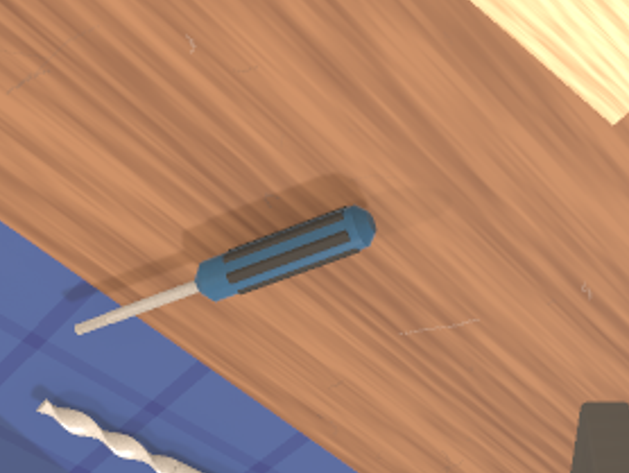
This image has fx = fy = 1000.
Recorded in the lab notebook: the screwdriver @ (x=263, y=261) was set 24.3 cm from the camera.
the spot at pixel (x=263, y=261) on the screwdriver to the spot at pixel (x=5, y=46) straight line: 7.4 cm
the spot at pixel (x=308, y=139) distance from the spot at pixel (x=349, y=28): 2.9 cm
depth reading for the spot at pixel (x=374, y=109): 22.7 cm
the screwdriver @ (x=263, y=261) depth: 24.3 cm
